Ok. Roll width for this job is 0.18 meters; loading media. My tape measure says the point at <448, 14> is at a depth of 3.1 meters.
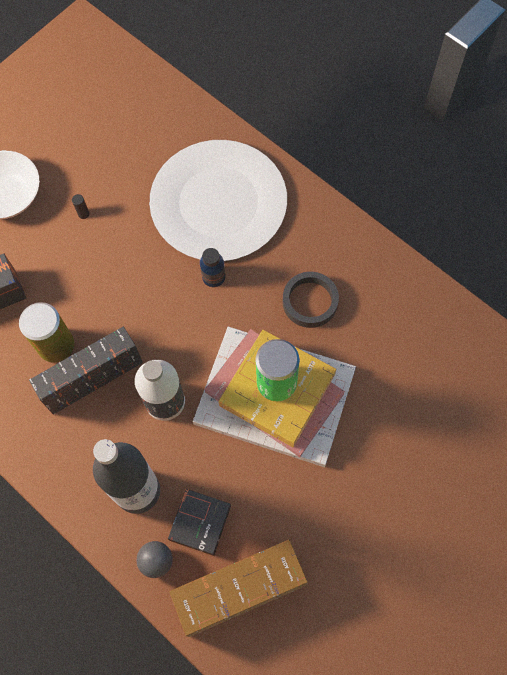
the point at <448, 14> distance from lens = 3.1 meters
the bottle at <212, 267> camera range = 1.77 meters
